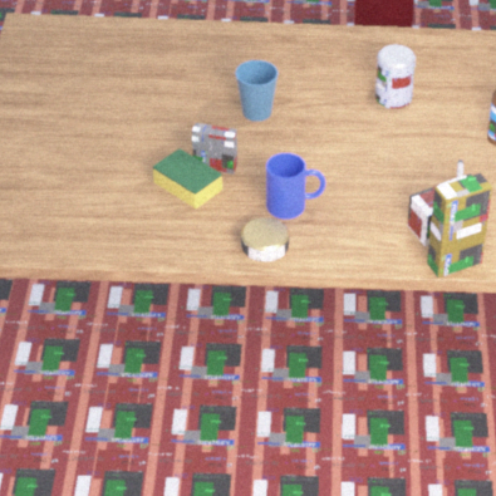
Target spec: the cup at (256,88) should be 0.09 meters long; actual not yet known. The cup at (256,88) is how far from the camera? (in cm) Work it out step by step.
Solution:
Physical size ≈ 11.8 cm
Edge pixels: (257, 60), (257, 121)
Size in pixels = 121 − 60 = 61 px
Focal length ≈ 1480 px
Depth = focal length × physical size ÷ size in pixels = 1480 × 11.8 ÷ 61 = 286.3 cm
